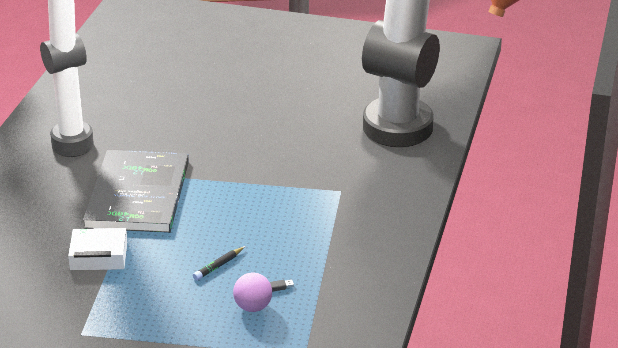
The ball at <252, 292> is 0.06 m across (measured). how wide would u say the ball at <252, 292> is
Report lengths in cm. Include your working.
True size = 6.0 cm (as stated)
There's nothing to calculate: the width is 6.0 cm.
